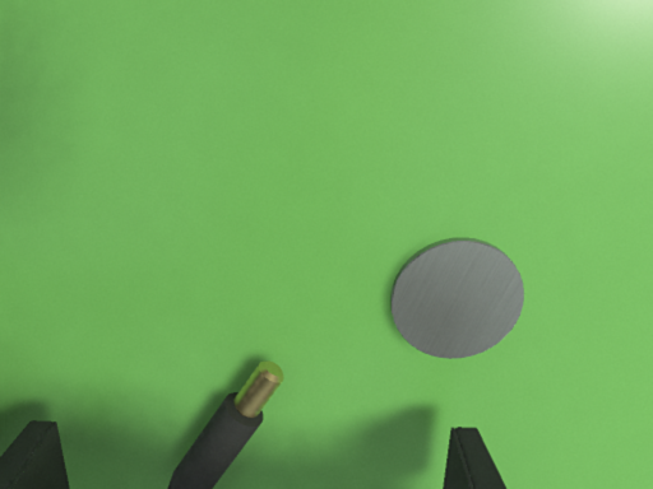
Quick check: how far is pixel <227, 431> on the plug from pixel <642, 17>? ~9.9 cm
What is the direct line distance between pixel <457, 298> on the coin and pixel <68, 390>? ~7.8 cm
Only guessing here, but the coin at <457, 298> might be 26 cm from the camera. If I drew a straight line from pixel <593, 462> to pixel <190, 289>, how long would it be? ~9.2 cm
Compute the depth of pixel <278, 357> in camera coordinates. ~10.9 cm
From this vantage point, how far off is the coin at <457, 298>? ~10.2 cm
